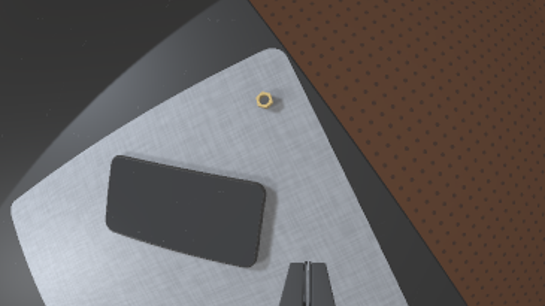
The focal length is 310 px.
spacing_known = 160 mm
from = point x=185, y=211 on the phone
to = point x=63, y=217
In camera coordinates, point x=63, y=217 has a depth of 289 mm.
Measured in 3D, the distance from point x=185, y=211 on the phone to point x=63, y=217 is 160 mm.
